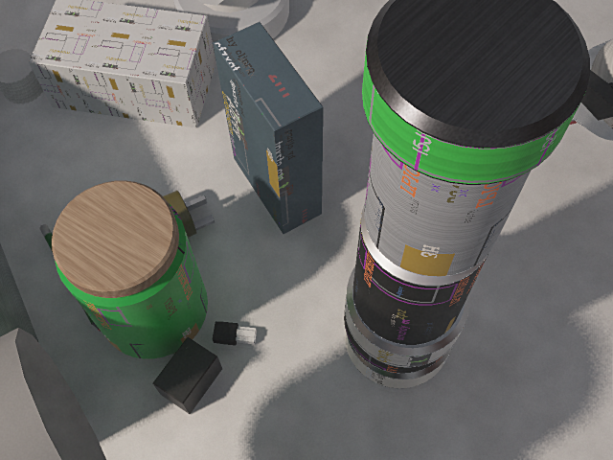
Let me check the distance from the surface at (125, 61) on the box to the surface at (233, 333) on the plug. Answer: Approx. 25.7 centimetres
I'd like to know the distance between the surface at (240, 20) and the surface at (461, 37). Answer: Approx. 46.6 centimetres
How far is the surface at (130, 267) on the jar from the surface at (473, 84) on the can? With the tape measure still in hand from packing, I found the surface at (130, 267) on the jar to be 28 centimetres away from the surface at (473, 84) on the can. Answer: 28 centimetres
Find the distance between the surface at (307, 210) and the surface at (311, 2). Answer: Approx. 25.4 centimetres
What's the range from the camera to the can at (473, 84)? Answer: Approx. 26.9 centimetres
